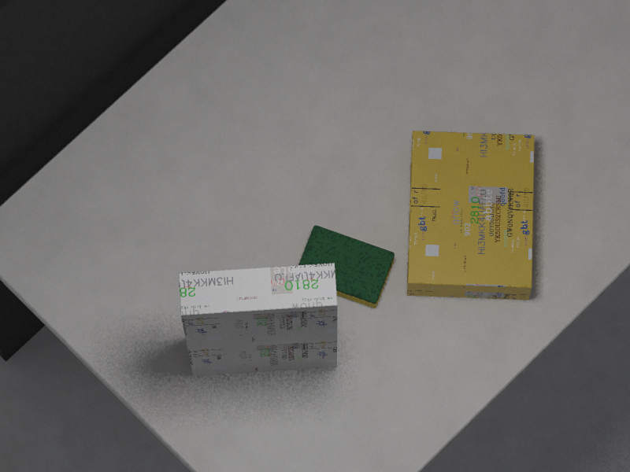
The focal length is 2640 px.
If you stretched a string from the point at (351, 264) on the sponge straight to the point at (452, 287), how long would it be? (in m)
~0.14 m

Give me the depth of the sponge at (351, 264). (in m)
~3.49 m

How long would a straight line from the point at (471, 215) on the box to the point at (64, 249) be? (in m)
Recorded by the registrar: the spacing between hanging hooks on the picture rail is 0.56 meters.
~0.54 m

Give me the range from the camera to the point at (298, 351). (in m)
~3.4 m

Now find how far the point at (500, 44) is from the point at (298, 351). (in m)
~0.54 m

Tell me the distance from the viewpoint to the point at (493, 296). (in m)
~3.5 m

